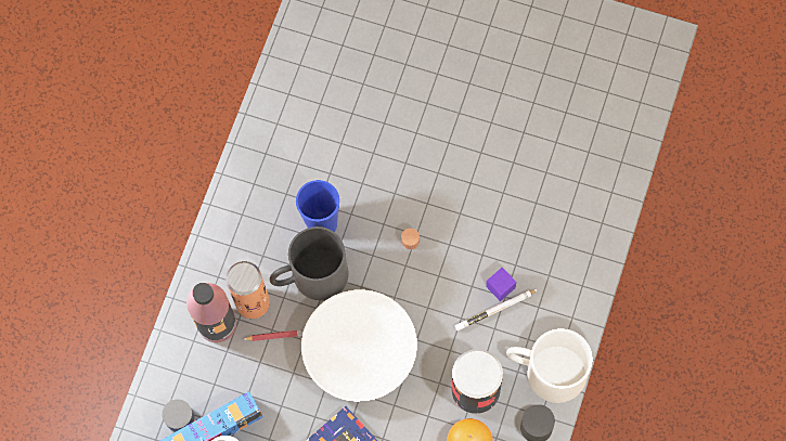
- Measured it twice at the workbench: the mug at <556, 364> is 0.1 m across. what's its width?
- 0.1 m
